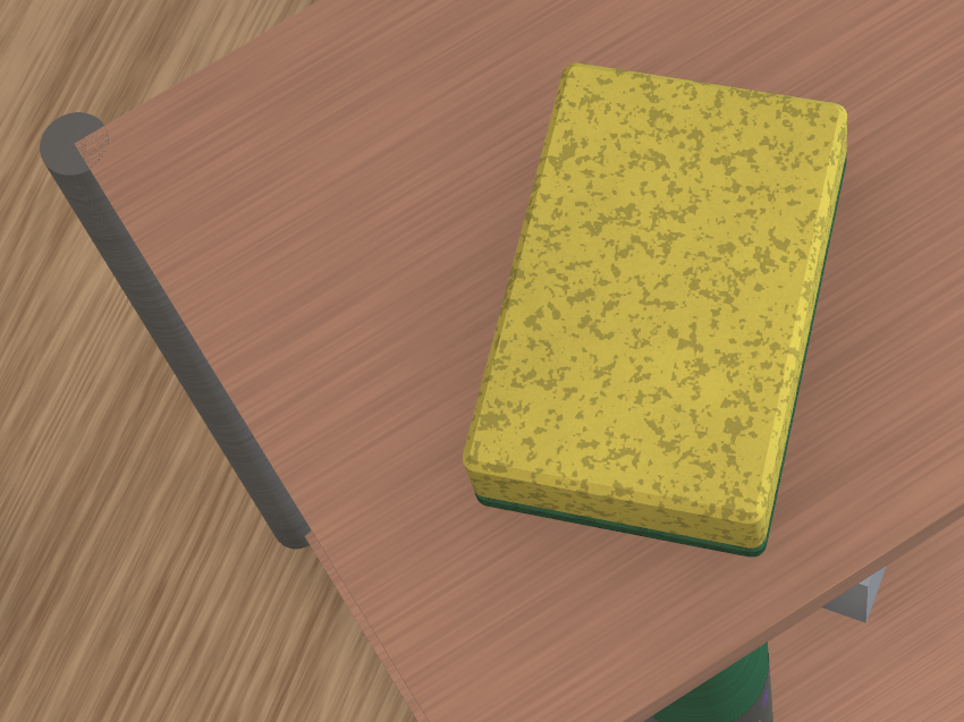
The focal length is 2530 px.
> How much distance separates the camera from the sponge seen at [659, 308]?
About 597mm.
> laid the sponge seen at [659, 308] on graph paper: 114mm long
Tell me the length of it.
114mm.
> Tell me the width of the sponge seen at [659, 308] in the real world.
About 74mm.
